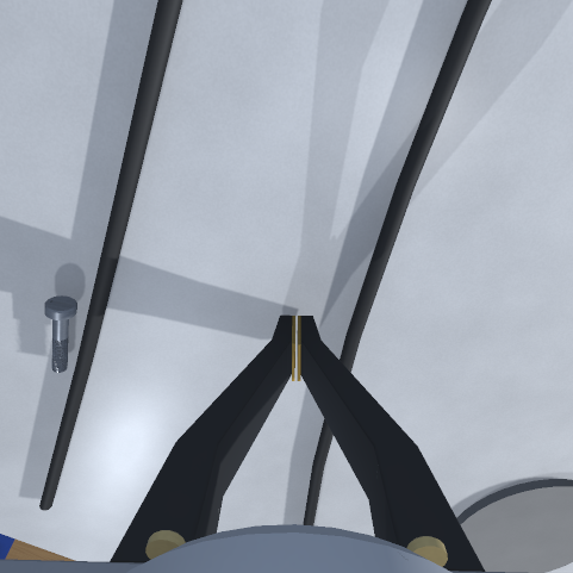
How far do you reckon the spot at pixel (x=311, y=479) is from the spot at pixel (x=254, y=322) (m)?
approx 0.09 meters

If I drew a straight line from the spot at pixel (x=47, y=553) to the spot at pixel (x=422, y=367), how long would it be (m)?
About 2.038 meters apart.

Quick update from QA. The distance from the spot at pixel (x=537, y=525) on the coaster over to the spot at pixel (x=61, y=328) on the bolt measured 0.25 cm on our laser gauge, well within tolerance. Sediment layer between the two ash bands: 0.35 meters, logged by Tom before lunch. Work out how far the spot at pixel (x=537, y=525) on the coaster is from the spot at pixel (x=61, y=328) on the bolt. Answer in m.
About 0.251 meters, going by the photo. Is 0.25 cm a typo?

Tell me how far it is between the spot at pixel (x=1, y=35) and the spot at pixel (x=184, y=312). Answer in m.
Looks like 0.092 meters.

